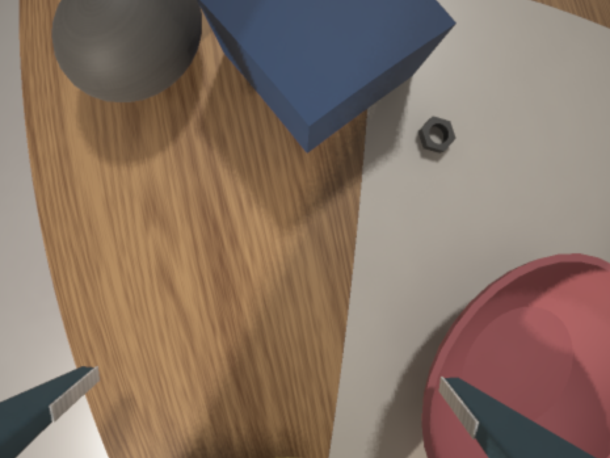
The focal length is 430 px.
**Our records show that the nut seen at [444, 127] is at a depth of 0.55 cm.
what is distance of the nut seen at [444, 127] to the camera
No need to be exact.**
Roughly 17 cm. The 0.55 cm figure must have the wrong number or unit.

